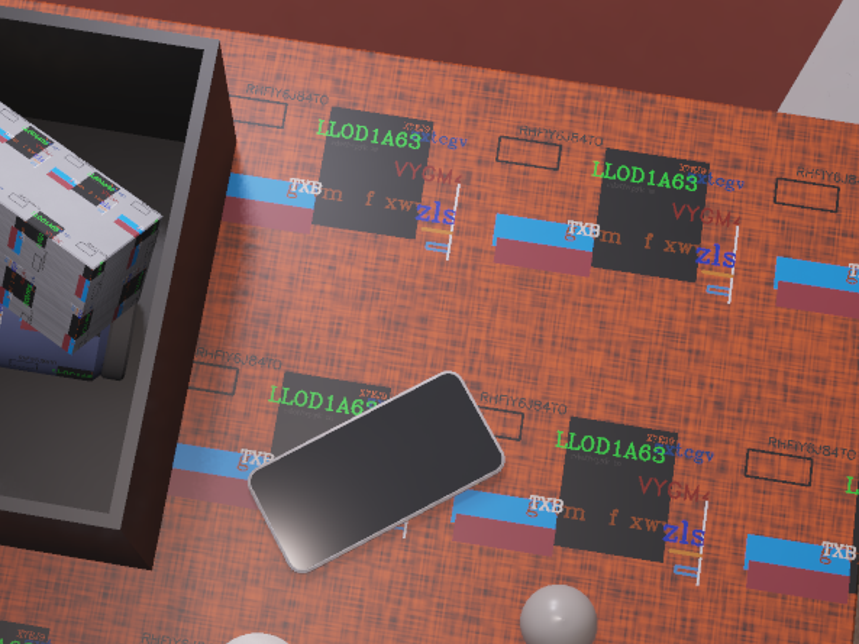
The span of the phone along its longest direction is 15.8 cm.
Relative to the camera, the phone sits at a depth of 120.3 cm.
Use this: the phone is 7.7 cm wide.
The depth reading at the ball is 114.3 cm.
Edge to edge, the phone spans 7.7 cm.
